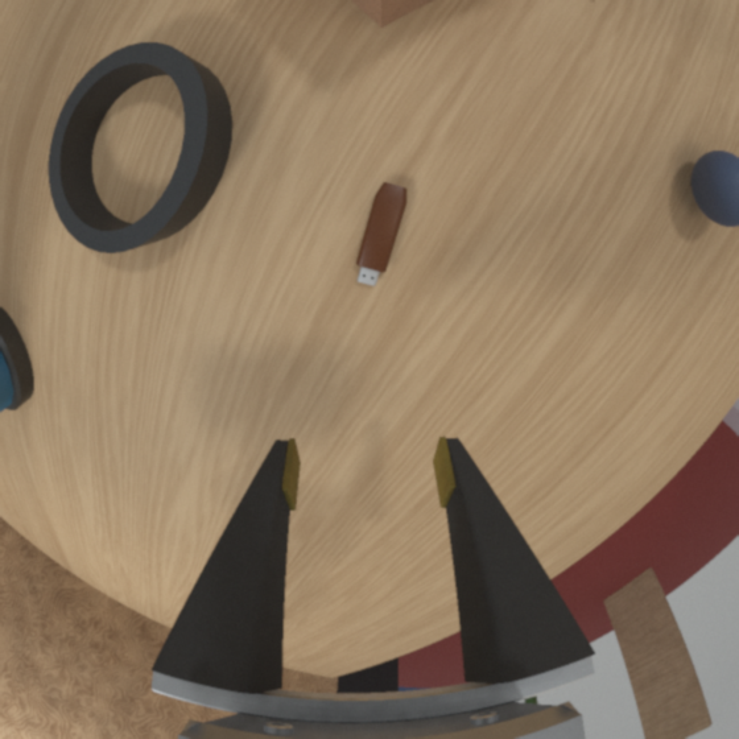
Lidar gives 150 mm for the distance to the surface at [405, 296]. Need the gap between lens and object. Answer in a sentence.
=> The surface at [405, 296] sits 150 mm from the camera.
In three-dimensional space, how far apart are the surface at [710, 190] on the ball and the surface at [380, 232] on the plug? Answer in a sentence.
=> The 3D distance between the surface at [710, 190] on the ball and the surface at [380, 232] on the plug comes to 164 mm.
